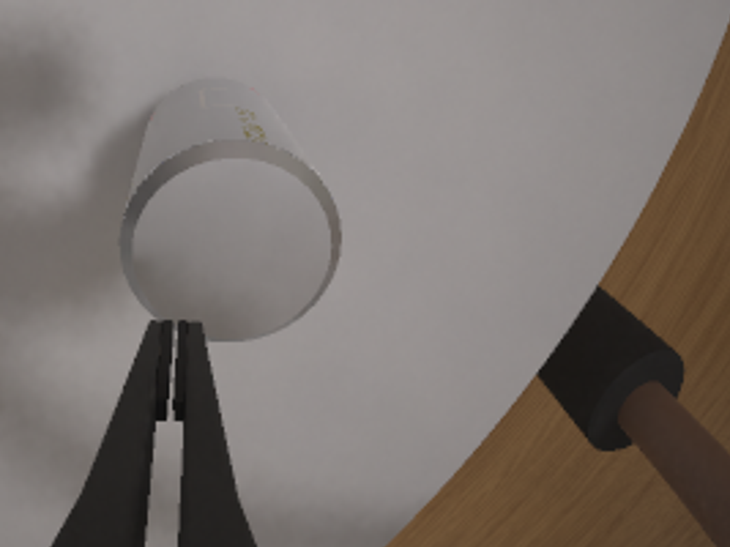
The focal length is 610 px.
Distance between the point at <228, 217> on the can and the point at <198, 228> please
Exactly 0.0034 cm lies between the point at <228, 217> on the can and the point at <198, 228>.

0.0034 cm can't be right. It looks like about 0.9 cm.

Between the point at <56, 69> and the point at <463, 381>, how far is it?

That's roughly 29.8 cm.

